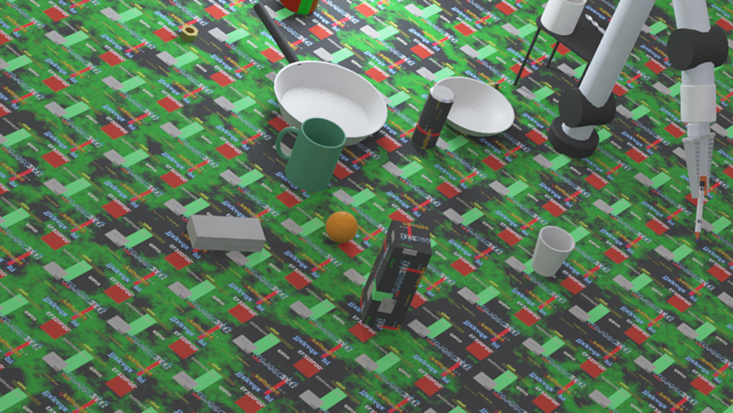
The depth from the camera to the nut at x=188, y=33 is 4.8 m.
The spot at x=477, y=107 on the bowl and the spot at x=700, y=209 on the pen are 0.6 m apart.
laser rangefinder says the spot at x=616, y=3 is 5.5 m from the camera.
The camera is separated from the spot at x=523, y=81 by 5.1 m.
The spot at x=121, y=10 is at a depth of 4.9 m.
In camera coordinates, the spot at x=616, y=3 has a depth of 5.5 m.
